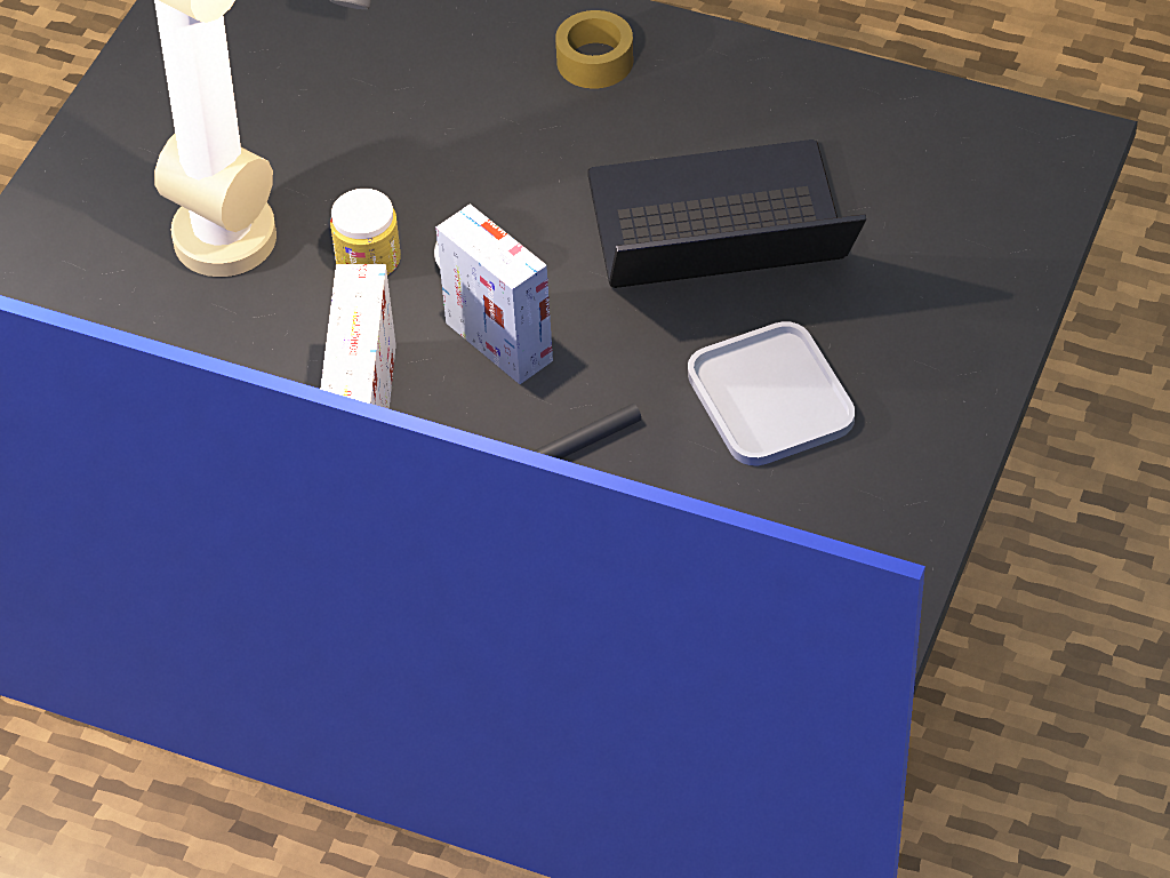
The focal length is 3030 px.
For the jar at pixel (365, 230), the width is 0.08 meters.
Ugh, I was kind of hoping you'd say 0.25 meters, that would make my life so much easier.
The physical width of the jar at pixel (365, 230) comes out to 0.08 meters.
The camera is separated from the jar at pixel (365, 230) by 4.01 meters.
